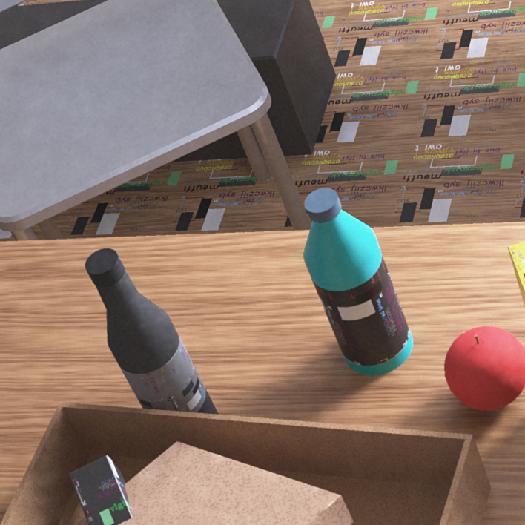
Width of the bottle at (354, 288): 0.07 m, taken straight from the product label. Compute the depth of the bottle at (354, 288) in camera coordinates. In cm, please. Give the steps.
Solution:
Actual size = 7.0 cm (your figure)
Endpoints: (318, 294), (386, 267)
Size in pixels = √((386 − 318)² + (294 − 267)²) = 73 px
Focal length ≈ 1710 px
Depth = focal length × actual size / size in pixels = 1710 × 7.0 / 73 = 164.0 cm
